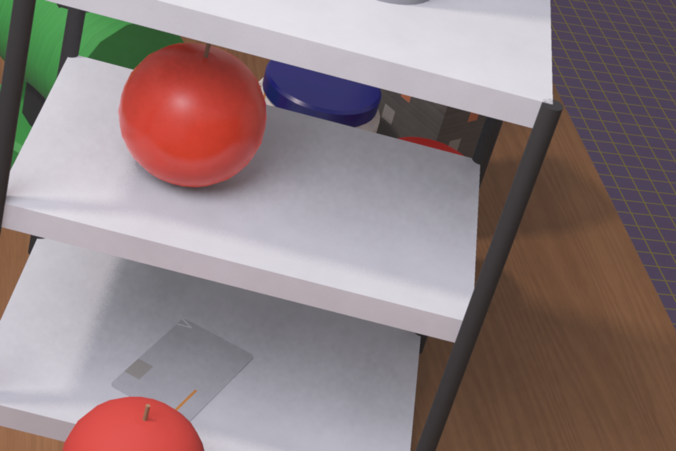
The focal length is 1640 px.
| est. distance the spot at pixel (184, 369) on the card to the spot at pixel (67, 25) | 0.222 m |
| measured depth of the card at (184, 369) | 1.01 m |
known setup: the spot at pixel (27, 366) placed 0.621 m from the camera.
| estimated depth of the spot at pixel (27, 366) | 0.621 m |
